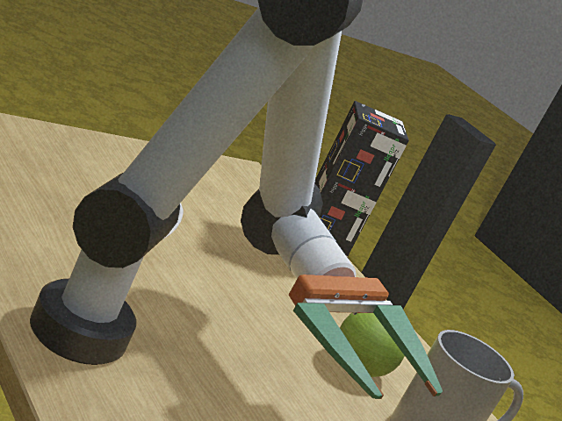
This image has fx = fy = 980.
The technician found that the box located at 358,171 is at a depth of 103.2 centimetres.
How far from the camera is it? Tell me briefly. The stated value is 103.2 centimetres.
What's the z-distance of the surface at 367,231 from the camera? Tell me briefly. Depth: 298.2 centimetres.
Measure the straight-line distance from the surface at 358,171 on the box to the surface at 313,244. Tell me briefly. It comes to 24.1 centimetres.
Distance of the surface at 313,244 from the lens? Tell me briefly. 80.8 centimetres from the camera.
